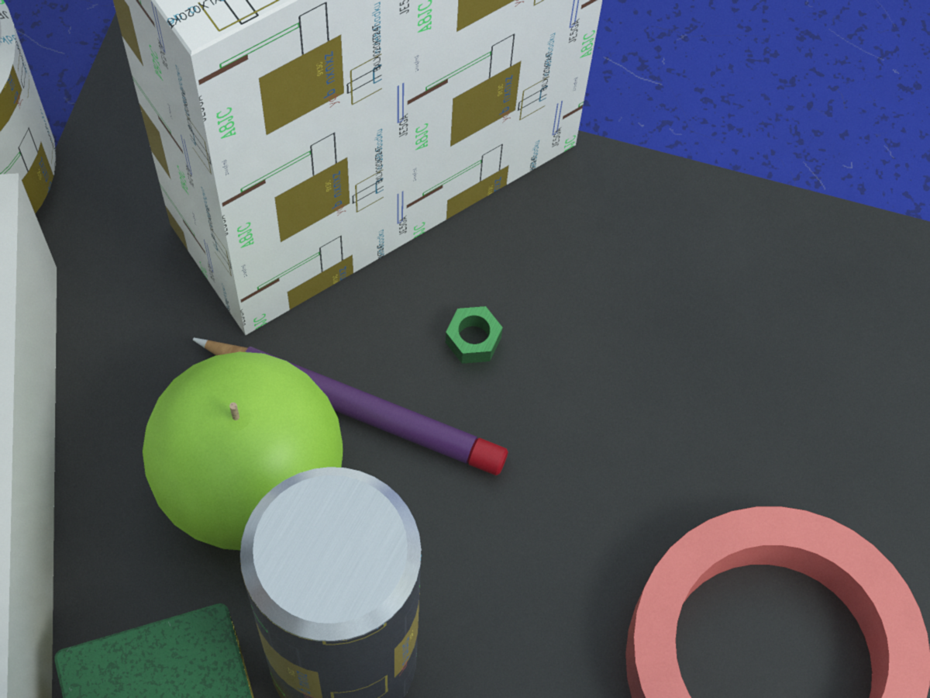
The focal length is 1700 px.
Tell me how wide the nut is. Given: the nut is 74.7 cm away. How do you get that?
Depth ≈ 74.7 cm (as stated)
Edge pixels: (446, 337), (501, 332)
Span in the image = √((501 − 446)² + (337 − 332)²) = 55 px
Real span = depth × span in the image / focal length = 74.7 × 55 / 1700 = 2.4 cm
